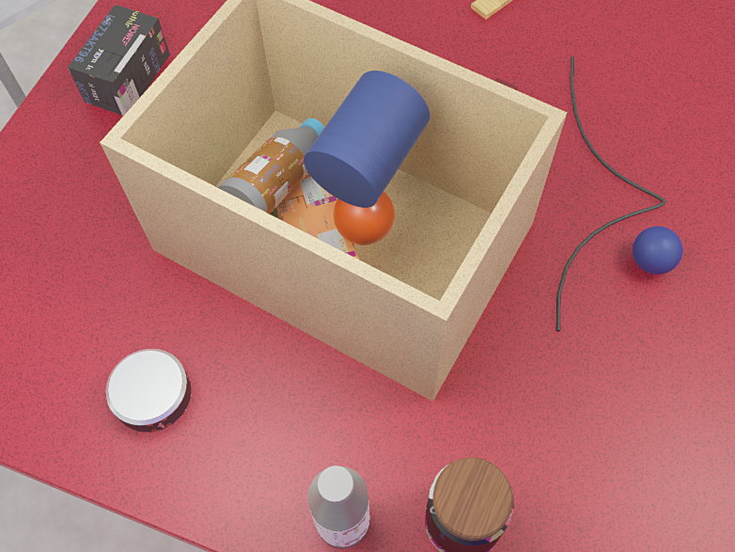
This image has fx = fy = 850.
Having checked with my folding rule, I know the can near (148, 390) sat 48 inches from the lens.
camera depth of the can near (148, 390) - 48 inches.
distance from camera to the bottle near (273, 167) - 47.6 inches.
